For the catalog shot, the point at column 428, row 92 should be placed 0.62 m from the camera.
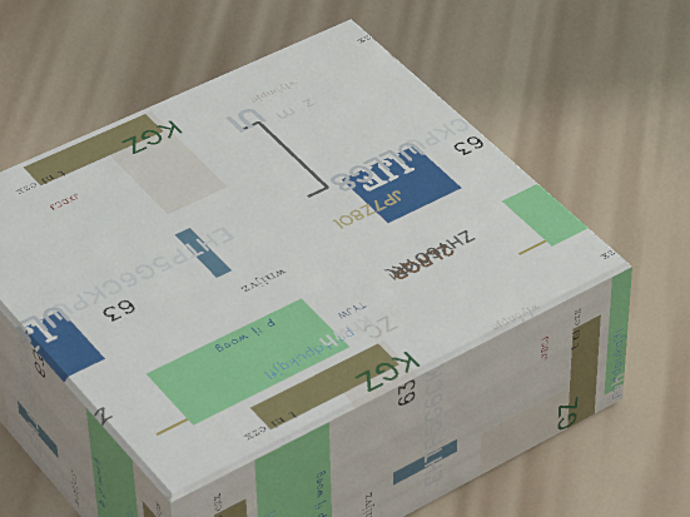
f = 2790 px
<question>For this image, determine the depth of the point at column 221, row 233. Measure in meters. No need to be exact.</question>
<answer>Close to 0.43 m.</answer>
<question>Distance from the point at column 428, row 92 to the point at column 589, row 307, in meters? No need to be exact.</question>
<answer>Close to 0.05 m.</answer>
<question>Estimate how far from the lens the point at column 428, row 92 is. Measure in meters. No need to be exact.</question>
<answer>It's about 0.45 m away.</answer>
